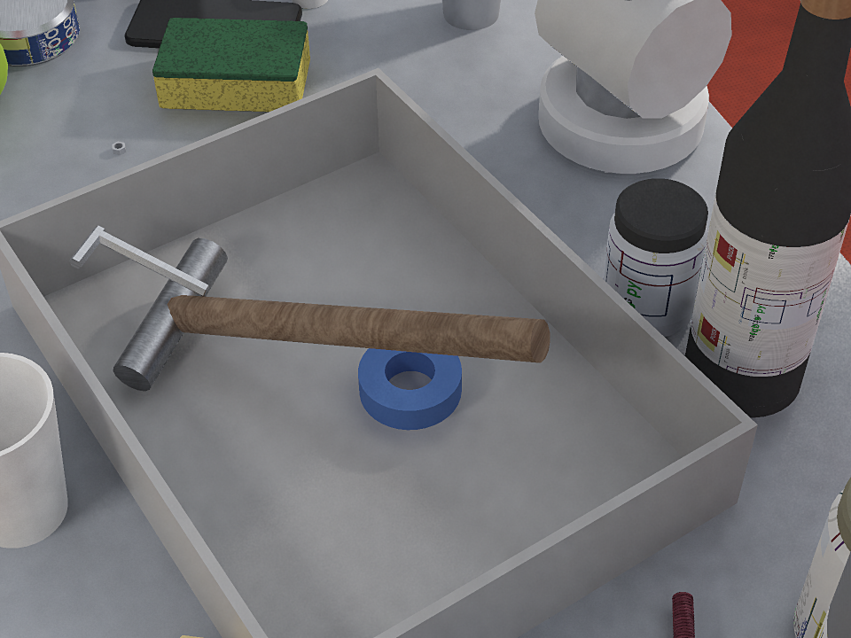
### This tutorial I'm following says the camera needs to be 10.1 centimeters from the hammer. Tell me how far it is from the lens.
~83.5 centimeters

